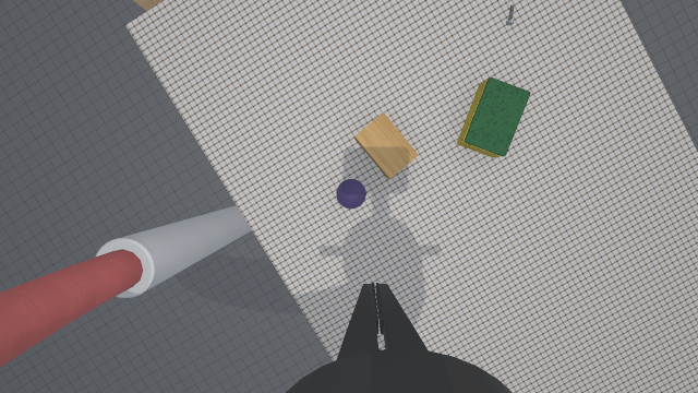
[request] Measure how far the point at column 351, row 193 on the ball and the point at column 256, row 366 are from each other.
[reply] 99.8 cm
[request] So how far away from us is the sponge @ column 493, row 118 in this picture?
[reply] 42.3 cm
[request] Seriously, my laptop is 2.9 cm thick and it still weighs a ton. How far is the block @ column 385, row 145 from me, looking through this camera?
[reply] 43.1 cm
